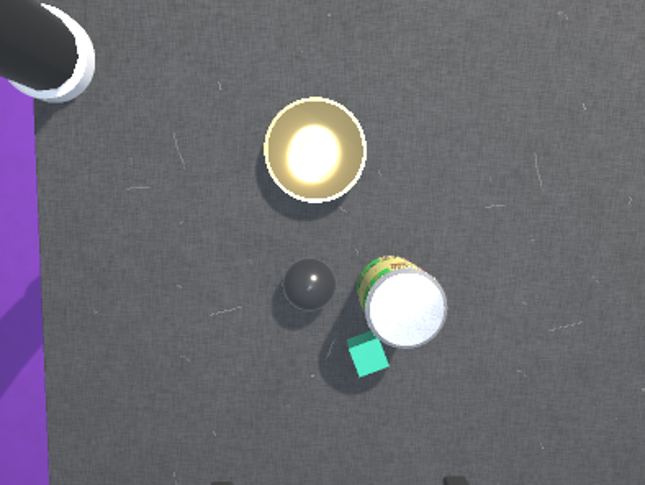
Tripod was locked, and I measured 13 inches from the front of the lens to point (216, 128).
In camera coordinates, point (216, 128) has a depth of 13 inches.
